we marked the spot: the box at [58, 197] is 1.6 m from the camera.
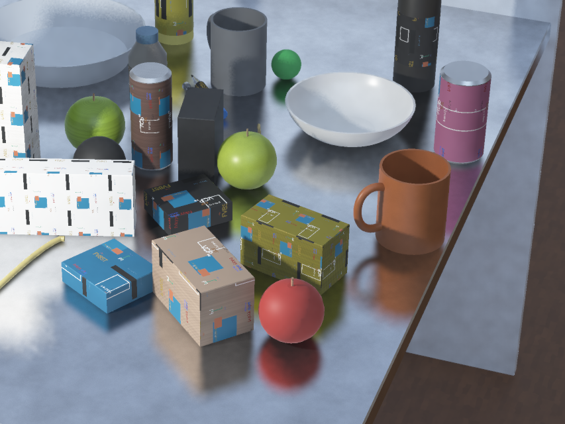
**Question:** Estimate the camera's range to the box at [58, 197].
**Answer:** 1.6 m

